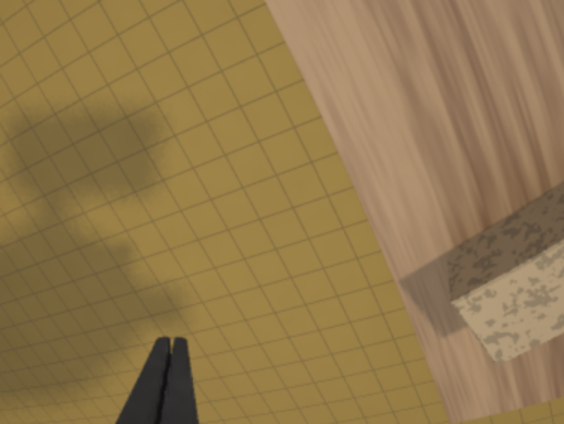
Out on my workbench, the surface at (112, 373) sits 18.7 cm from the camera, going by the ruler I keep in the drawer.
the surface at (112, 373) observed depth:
18.7 cm
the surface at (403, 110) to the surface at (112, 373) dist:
12.8 cm
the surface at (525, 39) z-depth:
11.3 cm
